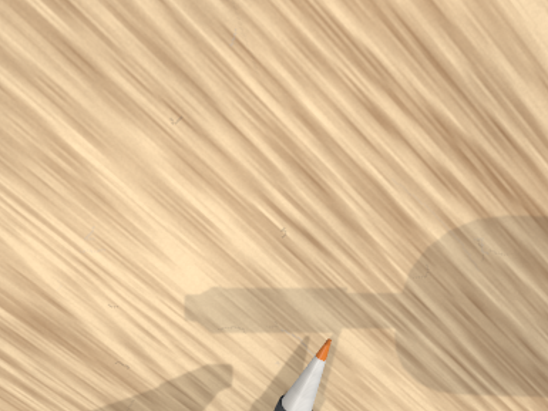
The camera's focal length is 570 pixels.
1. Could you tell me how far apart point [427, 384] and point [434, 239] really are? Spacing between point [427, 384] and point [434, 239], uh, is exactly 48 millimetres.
It comes to 48 millimetres.
